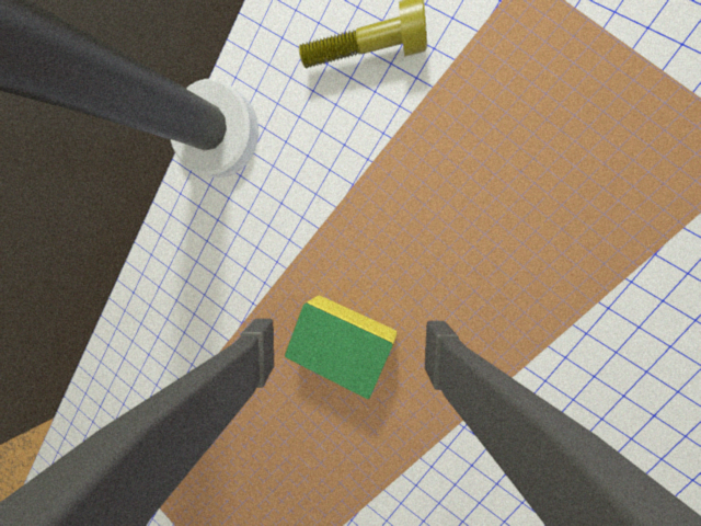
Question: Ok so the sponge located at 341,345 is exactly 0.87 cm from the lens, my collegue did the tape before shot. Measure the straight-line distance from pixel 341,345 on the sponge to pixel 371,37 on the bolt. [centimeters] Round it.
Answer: Around 26 cm

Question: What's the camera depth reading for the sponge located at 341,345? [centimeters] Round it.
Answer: 0.87 cm can't be right. It looks like about 28 cm.

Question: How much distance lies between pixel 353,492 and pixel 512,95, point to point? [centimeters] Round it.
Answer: Around 40 cm

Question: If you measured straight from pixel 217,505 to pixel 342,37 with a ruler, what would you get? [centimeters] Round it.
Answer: Around 51 cm

